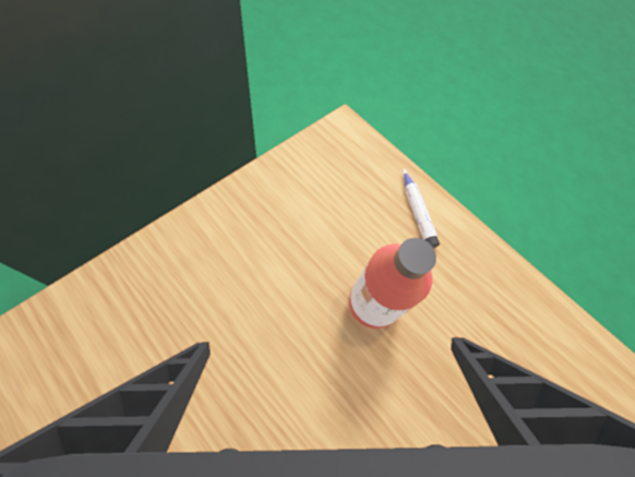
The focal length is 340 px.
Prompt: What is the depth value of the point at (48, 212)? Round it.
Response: It's 25 inches away.

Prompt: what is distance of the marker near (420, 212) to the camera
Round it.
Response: Somewhere near 17 inches.

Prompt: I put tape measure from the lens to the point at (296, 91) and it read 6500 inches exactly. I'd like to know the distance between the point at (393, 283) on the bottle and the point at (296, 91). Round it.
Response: Roughly 51 inches in a straight line.

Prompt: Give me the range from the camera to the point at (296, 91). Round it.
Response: That 6500 inches doesn't fit this picture. I'd estimate 55 inches.

